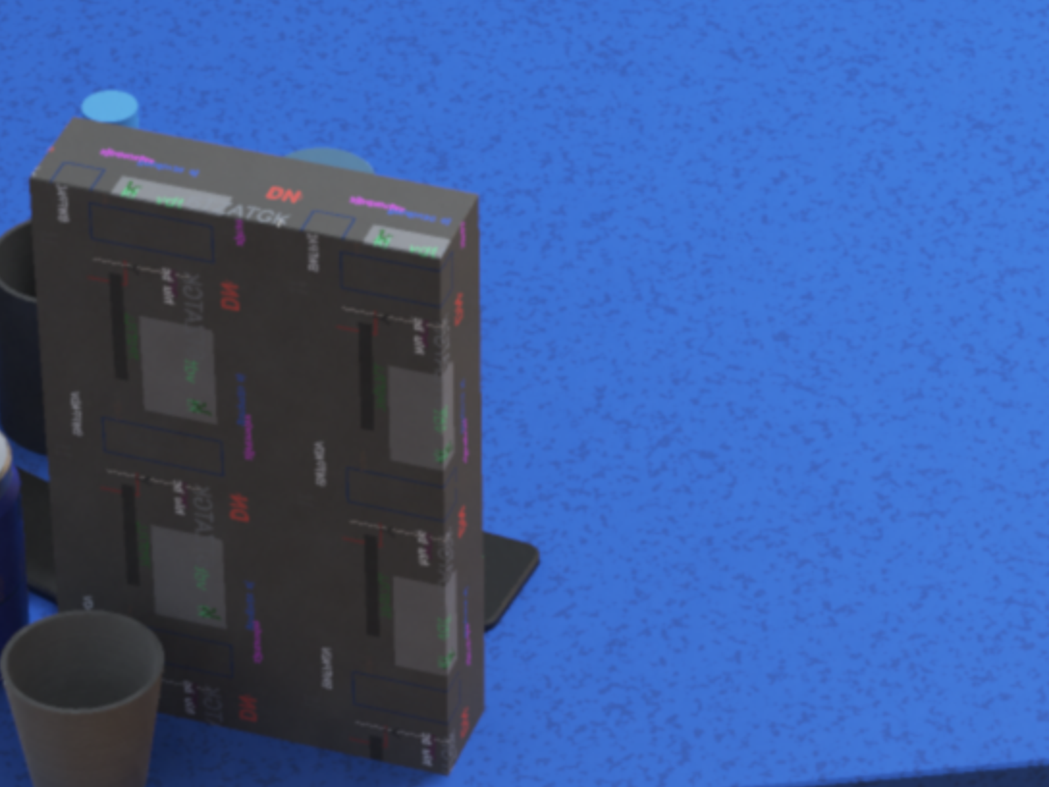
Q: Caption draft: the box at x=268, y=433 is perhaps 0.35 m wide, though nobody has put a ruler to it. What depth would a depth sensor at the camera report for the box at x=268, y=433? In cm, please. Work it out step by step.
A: Physical size ≈ 21.8 cm
Opposite edges: (46, 449), (480, 443)
Apparent size = sqrt((480 - 46)^2 + (449 - 443)^2) = 434 px
Focal length ≈ 5930 px
Depth = focal length * physical size / apparent size = 5930 * 21.8 / 434 = 297.9 cm
